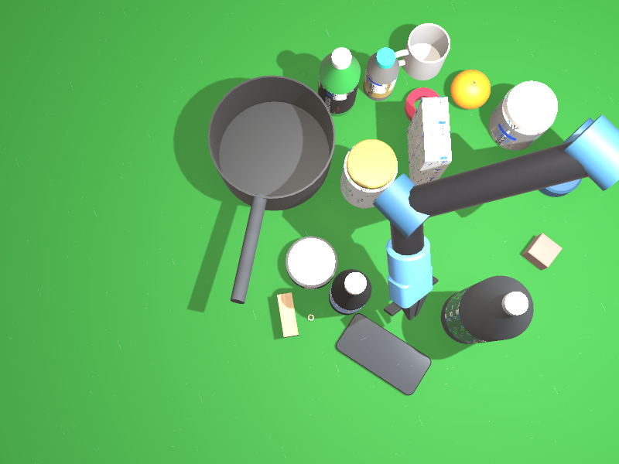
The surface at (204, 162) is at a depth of 53.6 inches.
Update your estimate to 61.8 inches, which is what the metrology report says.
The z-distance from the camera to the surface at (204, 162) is 61.8 inches.
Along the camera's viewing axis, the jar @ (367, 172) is 54.7 inches out.
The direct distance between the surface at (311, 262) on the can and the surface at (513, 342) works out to 16.2 inches.
